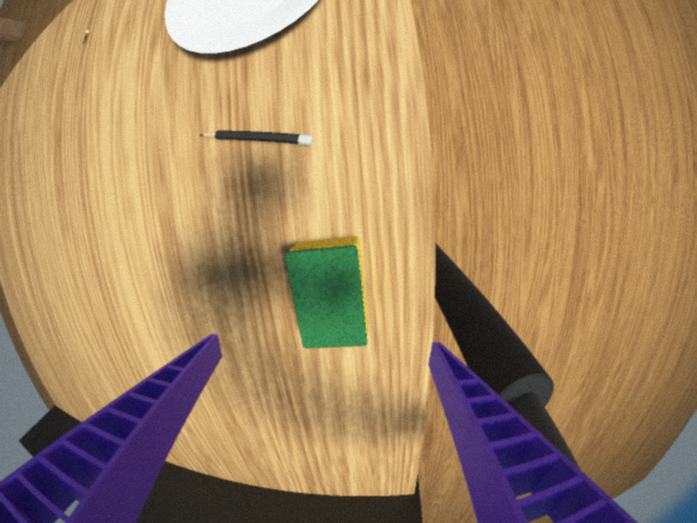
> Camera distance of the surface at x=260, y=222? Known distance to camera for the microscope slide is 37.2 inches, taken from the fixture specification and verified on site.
approx. 9.6 inches
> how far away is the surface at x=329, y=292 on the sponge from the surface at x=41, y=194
approx. 19.9 inches
